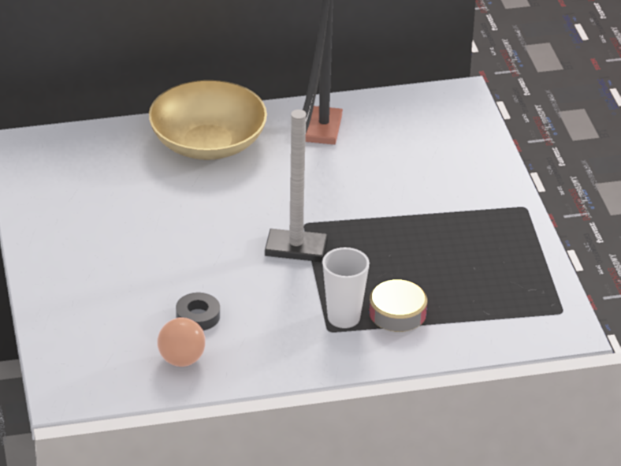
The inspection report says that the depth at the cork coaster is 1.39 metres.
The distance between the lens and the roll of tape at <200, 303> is 3.37 metres.
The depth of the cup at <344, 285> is 3.28 metres.
